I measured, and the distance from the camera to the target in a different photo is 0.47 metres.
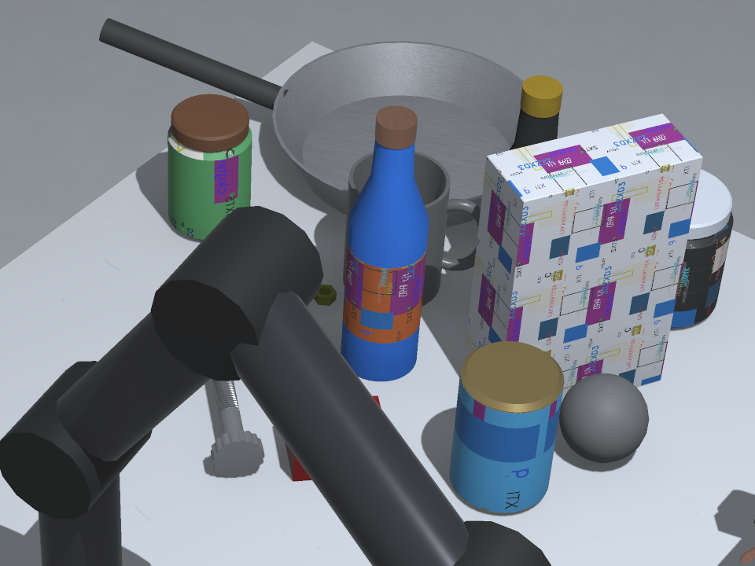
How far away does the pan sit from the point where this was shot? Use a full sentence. The range from the camera to the pan is 1.97 metres.
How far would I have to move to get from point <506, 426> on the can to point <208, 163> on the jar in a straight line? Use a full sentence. The segment joining point <506, 426> on the can and point <208, 163> on the jar has a length of 0.37 metres.
